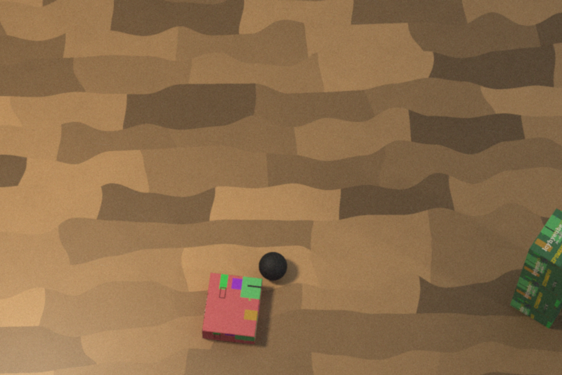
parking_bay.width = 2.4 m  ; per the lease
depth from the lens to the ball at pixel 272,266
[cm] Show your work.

Real size ≈ 3.9 cm
Edge pixels: (258, 266), (287, 266)
Size in the image = 287 - 258 = 29 px
Focal length ≈ 1870 px
Distance from the camera = focal length × real size / size in the image = 1870 × 3.9 / 29 = 251.5 cm
